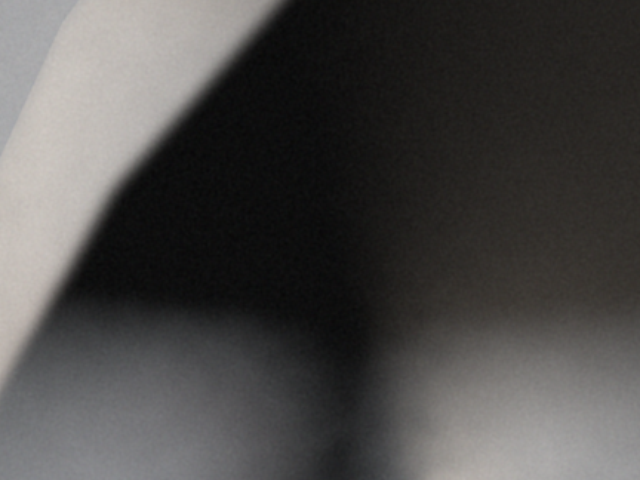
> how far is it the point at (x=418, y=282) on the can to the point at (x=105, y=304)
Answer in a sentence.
As the crow flies, the point at (x=418, y=282) on the can to the point at (x=105, y=304) is 0.4 cm.
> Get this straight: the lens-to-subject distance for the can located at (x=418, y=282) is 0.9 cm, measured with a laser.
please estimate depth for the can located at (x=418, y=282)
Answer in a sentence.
The can located at (x=418, y=282) is at a depth of 0.9 cm.
